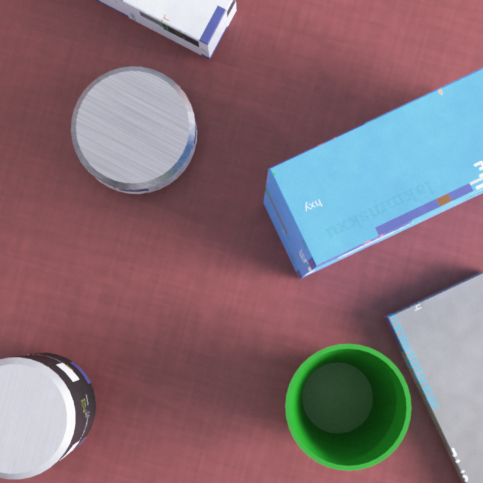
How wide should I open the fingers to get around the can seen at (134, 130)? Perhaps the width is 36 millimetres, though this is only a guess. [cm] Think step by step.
Distance from the camera: about 81.4 cm
Edge pixels: (89, 84), (179, 174)
Apparent span = sqrt((179 - 89)^2 + (174 - 84)^2) = 127 px
Focal length: about 1200 px
Real span = distance from the camera * apparent span / focal length = 81.4 * 127 / 1200 = 8.6 cm
